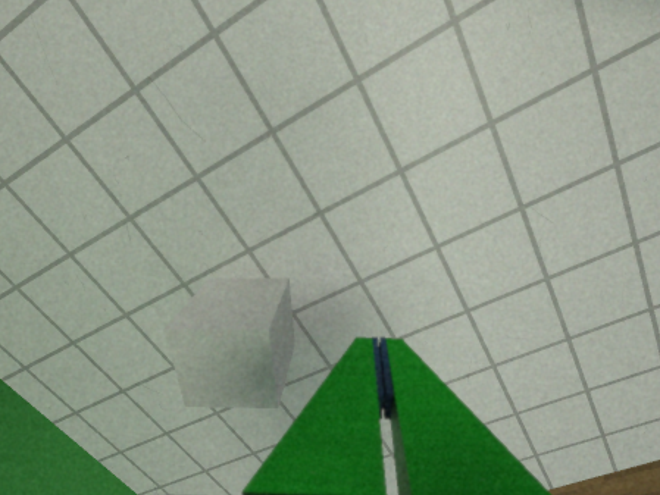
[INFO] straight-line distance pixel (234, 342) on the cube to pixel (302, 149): 0.081 meters
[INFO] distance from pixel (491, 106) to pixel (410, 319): 0.101 meters
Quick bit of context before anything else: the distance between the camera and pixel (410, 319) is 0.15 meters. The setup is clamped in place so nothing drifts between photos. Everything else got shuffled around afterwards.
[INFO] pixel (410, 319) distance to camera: 0.15 meters
